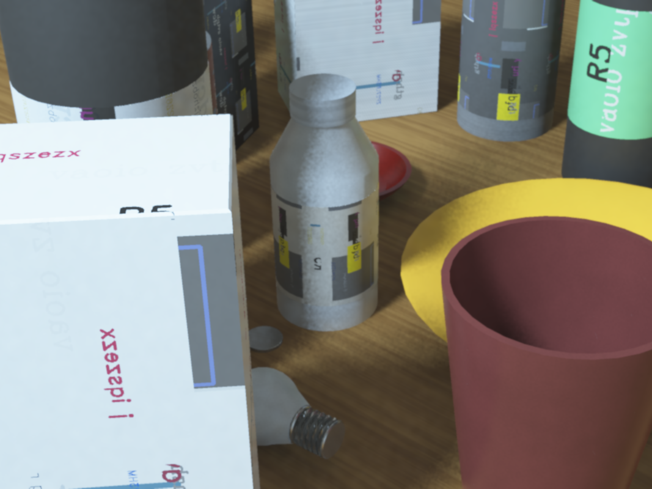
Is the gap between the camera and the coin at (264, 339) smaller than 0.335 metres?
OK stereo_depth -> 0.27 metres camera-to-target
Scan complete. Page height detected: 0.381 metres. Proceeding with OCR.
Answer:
yes
